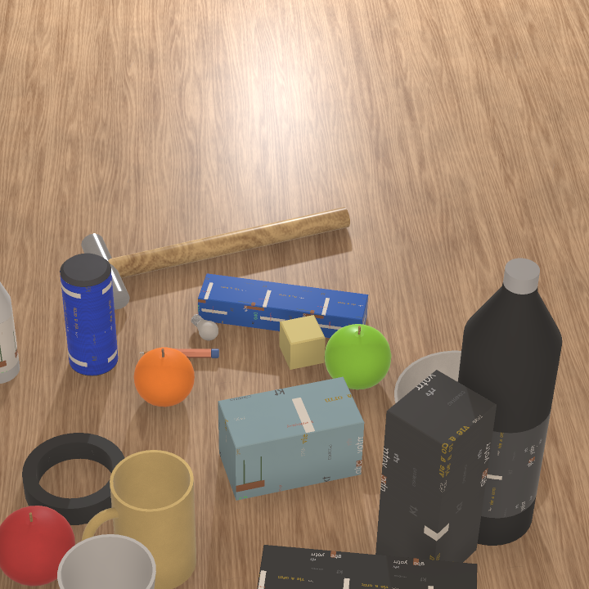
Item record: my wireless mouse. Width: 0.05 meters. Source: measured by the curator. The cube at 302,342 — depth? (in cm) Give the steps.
Physical size ≈ 5.0 cm
Edges: (279, 346), (324, 337)
Size in the image = √((324 − 279)² + (346 − 337)²) = 46 px
Focal length ≈ 1570 px
Depth = focal length × physical size / size in the image = 1570 × 5.0 / 46 = 170.7 cm
